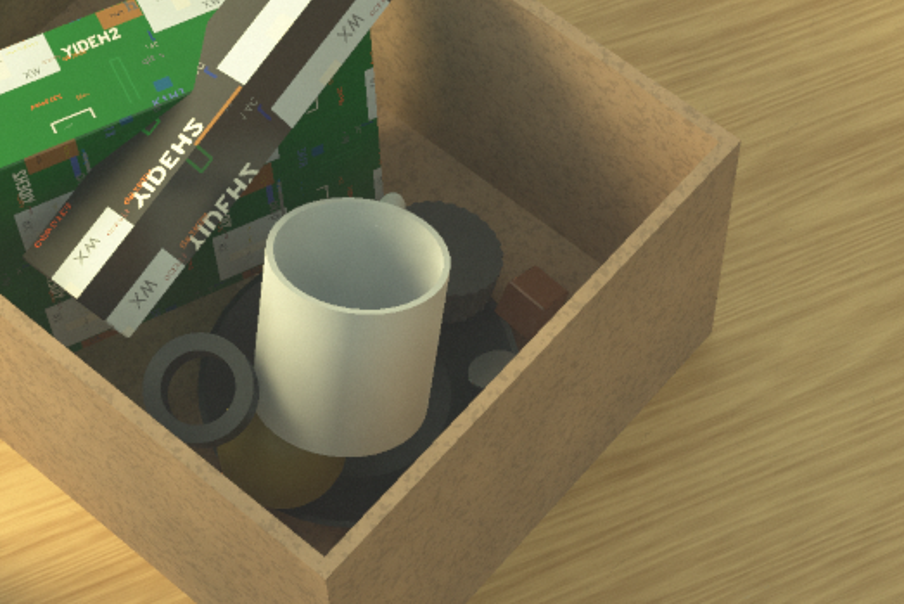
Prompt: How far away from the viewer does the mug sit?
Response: 39.4 inches.

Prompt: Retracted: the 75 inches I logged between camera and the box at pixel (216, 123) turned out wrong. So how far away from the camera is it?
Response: 39.9 inches.

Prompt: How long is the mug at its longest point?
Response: 4.4 inches.

